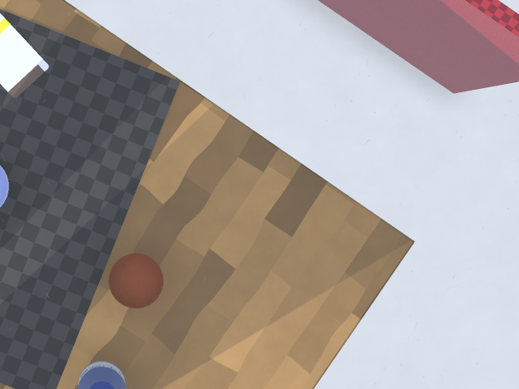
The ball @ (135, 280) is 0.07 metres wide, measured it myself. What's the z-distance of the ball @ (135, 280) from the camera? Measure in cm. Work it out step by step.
Actual span ≈ 7.0 cm (from the question)
Opposite edges: (109, 280), (163, 280)
Apparent span = 163 - 109 = 54 px
Focal length ≈ 3090 px
Distance from the camera = focal length · actual span / apparent span = 3090 · 7.0 / 54 = 400.6 cm
